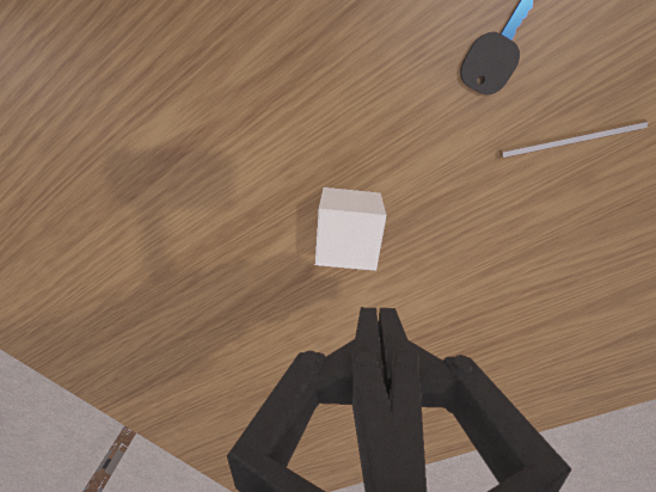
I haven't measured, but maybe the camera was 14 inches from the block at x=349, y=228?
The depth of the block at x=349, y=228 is 6 inches.
